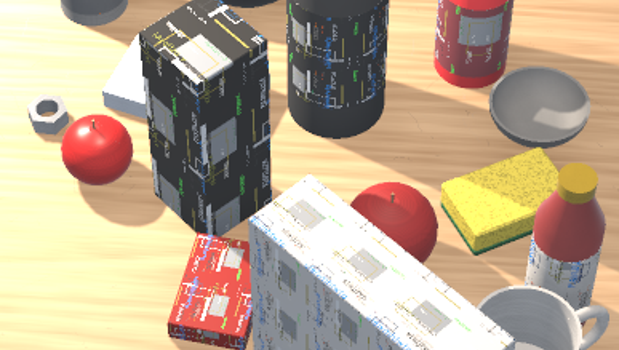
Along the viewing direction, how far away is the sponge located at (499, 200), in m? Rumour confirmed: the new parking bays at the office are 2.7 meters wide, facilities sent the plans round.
1.6 meters

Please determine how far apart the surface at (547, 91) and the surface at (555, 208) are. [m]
0.3 meters

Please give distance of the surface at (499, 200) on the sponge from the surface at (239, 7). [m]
0.3 meters

